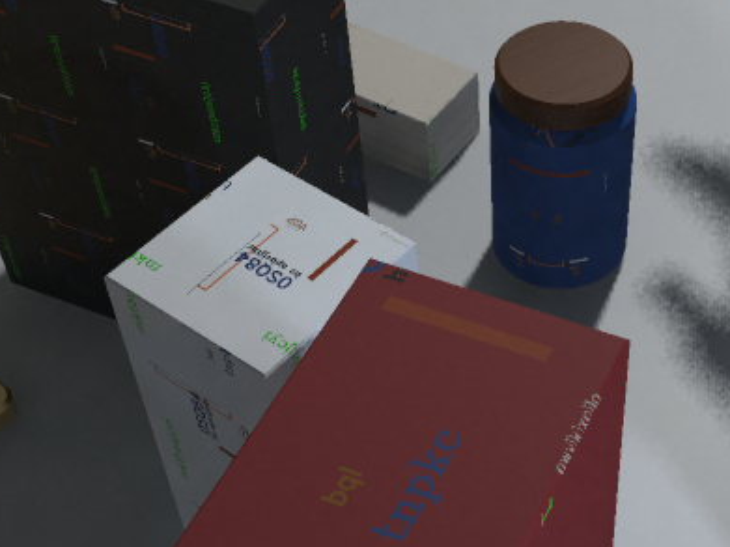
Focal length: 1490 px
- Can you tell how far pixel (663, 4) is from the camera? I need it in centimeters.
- The distance between the lens and pixel (663, 4) is 85.7 cm.
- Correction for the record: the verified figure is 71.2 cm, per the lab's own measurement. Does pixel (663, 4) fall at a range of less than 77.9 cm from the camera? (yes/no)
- yes
